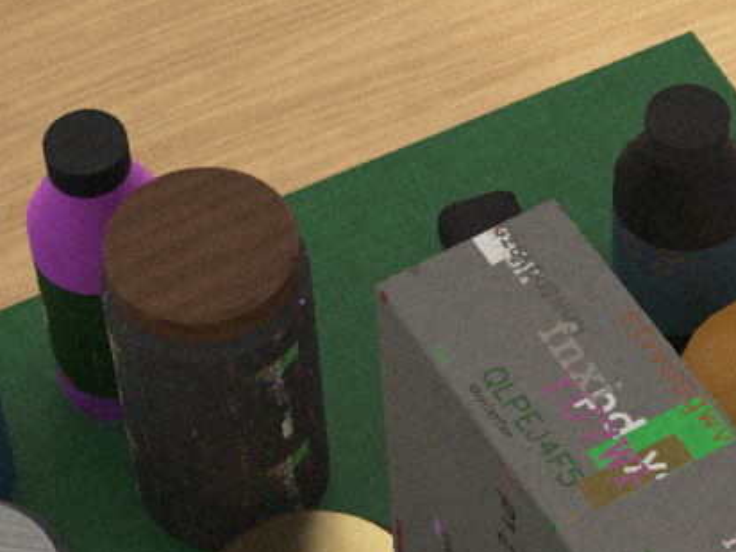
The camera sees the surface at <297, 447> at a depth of 1131 mm.
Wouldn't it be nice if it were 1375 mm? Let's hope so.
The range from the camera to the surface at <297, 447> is 1131 mm.
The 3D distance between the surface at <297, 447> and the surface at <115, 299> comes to 99 mm.
